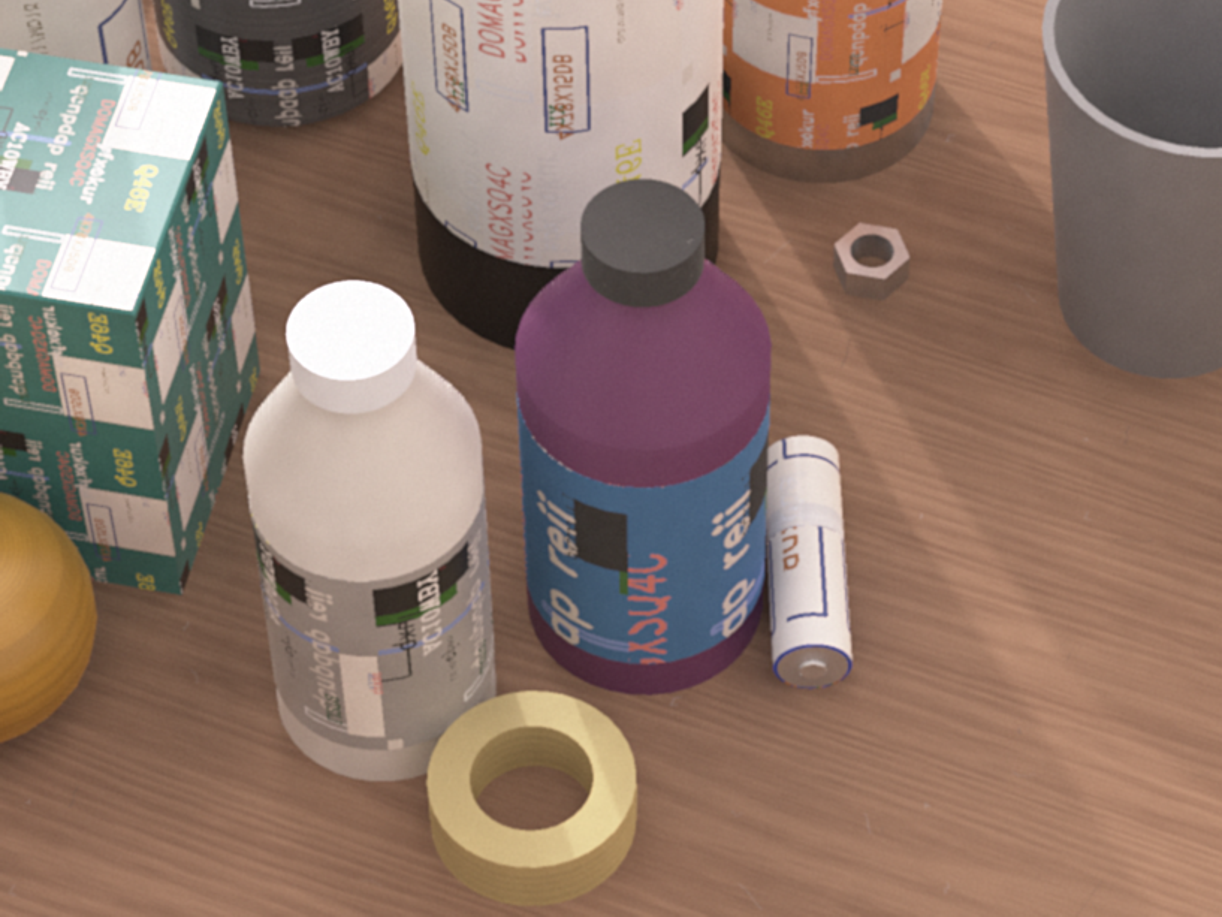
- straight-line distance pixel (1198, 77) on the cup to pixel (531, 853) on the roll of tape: 30 centimeters
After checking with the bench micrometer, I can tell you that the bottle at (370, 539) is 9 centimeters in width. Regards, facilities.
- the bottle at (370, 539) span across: 9 centimeters
